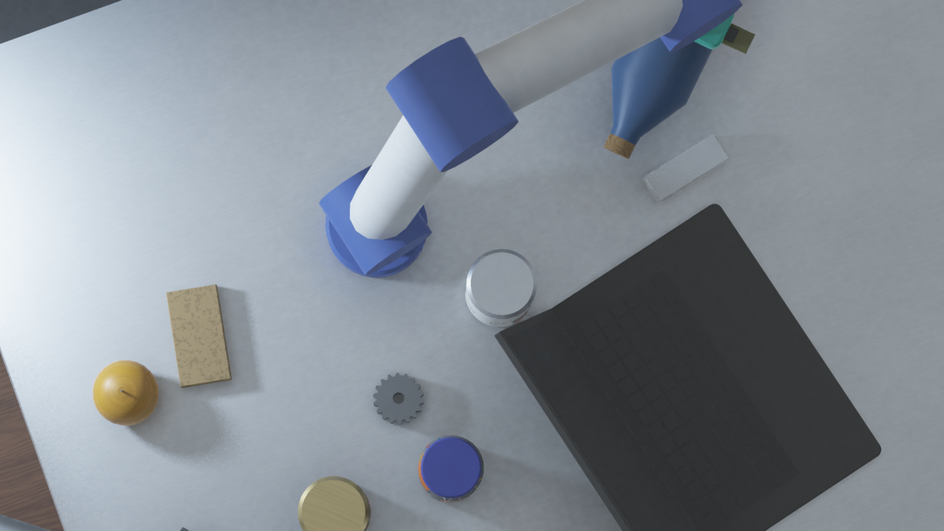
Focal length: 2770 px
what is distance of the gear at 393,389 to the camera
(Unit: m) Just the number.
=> 2.97
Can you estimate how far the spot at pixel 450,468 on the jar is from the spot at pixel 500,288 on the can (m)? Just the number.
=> 0.2
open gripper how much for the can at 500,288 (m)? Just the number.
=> 0.07
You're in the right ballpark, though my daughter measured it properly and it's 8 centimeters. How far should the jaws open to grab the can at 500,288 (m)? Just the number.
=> 0.08
